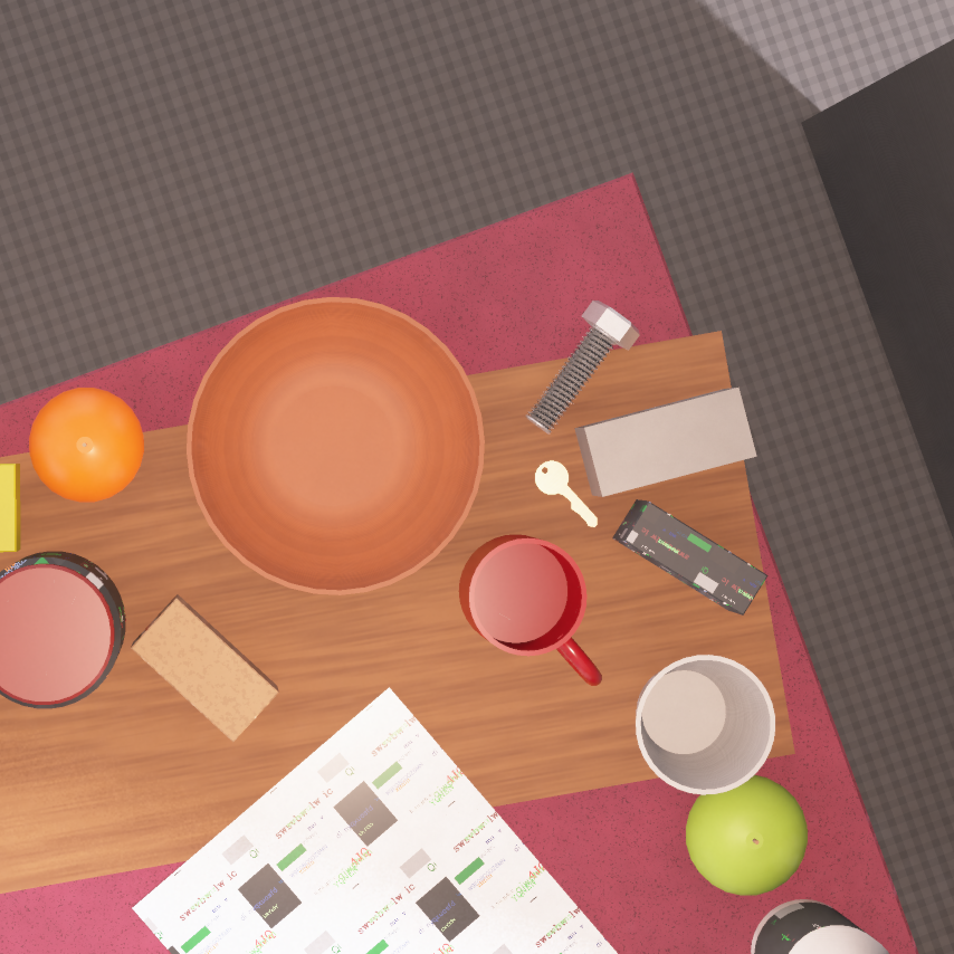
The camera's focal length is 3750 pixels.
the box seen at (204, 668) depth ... 2.26 m
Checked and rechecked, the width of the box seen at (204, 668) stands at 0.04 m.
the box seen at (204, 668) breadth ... 0.04 m
